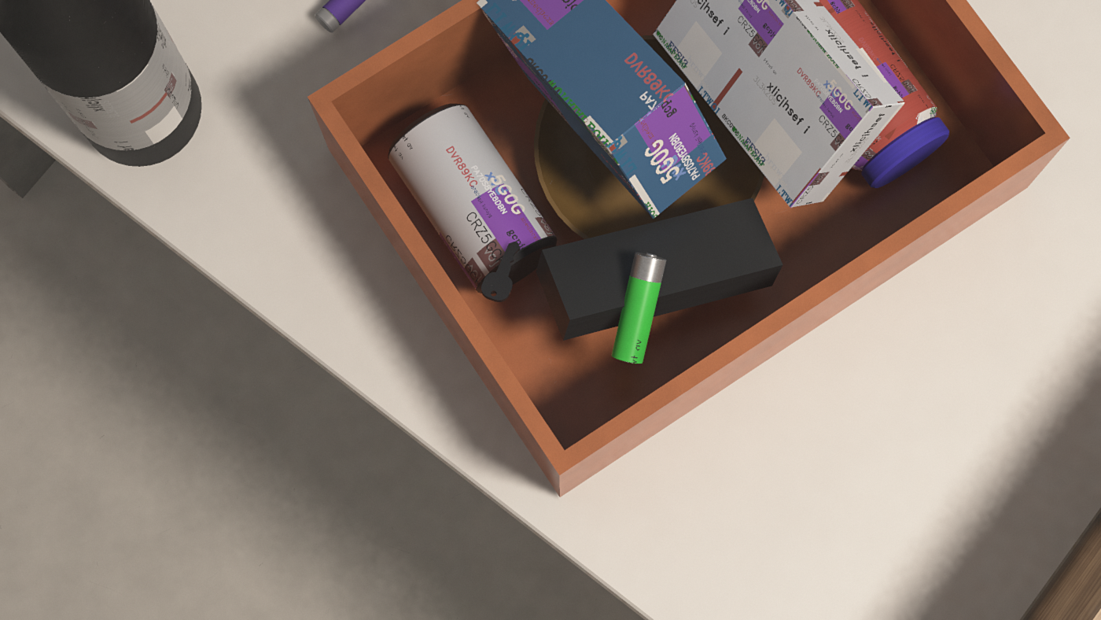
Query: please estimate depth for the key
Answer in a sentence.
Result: That's 4.2 ft.
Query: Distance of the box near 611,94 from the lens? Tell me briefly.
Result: Looks like 4 ft.
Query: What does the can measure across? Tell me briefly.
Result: Probably around 0.2 ft.
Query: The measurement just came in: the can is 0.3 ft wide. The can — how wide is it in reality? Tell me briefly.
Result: 0.3 ft
